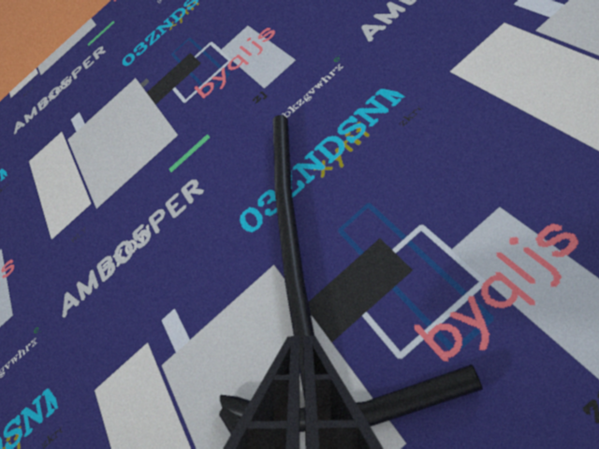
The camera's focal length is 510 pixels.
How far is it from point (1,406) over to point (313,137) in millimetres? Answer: Around 155 millimeters, point to point.
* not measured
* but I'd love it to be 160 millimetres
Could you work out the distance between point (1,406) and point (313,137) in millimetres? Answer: They're about 155 millimeters apart.
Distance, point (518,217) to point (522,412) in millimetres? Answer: Estimated: 50 millimeters.
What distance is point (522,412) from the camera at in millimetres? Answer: 112 millimeters or so.
